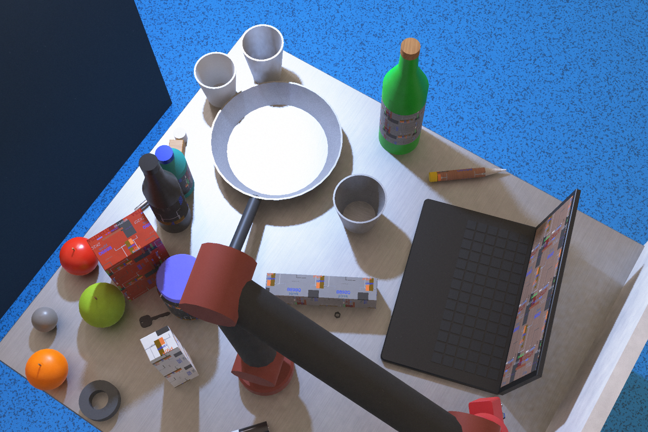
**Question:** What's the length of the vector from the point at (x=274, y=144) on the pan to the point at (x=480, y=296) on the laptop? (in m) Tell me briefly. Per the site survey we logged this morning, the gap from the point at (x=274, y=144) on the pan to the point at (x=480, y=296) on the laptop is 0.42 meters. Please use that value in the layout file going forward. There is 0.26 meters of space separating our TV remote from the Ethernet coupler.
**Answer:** No need to estimate: it's 0.42 meters.

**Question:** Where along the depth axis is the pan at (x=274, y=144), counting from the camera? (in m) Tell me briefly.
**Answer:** The depth is 1.45 meters.

